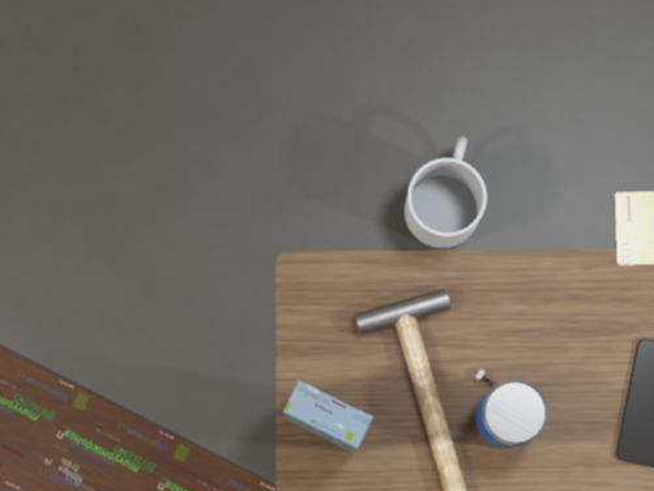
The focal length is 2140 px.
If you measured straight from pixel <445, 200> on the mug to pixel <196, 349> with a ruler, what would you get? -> about 0.34 metres
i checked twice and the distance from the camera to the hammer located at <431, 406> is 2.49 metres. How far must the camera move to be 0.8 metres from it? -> 1.69 metres
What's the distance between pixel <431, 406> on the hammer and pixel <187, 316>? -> about 0.31 metres
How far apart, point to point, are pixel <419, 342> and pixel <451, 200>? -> about 0.18 metres
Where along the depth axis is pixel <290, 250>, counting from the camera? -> about 2.54 metres
